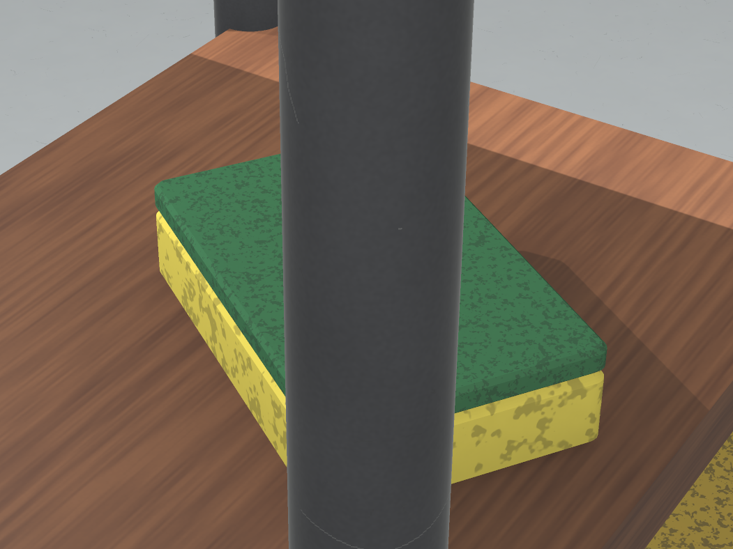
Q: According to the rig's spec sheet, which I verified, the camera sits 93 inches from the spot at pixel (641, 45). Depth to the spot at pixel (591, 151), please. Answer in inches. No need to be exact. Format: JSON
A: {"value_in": 15}
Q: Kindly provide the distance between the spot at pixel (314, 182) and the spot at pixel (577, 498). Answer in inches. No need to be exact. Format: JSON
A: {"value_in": 5}
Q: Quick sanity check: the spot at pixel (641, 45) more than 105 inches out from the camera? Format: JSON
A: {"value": false}
